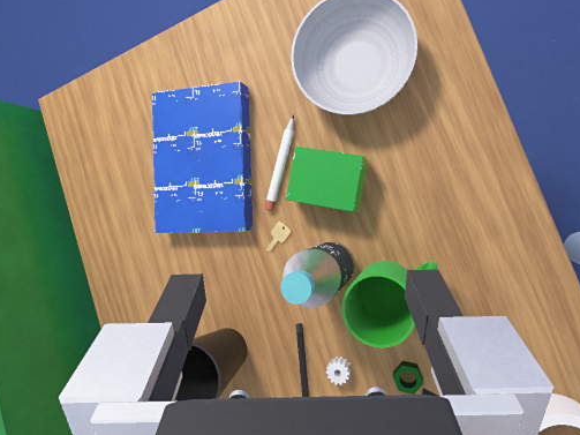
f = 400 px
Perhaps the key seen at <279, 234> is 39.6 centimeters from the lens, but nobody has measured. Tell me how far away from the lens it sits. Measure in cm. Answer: 55.9 centimeters.
